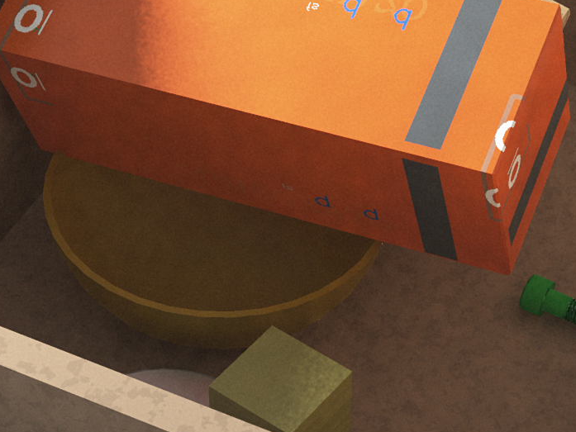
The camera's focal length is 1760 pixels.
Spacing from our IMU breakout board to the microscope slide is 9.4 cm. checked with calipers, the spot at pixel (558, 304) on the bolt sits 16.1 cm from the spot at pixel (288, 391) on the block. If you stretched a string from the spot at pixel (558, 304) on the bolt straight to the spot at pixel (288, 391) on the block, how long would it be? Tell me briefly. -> From what you told me, 16.1 cm.
